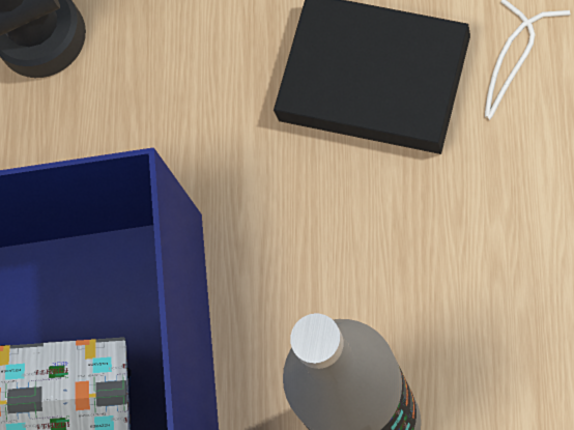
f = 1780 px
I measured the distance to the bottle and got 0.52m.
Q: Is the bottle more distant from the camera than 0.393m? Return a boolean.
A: true
